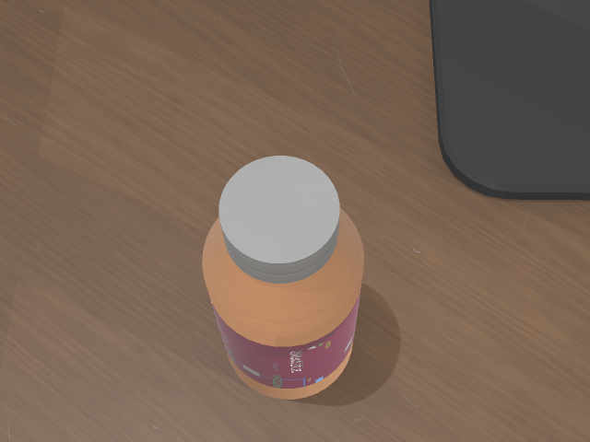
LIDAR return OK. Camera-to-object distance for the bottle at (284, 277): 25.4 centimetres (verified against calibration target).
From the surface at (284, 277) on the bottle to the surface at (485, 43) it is 21.7 centimetres.
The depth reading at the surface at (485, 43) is 41.6 centimetres.
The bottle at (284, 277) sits 25.4 centimetres from the camera.
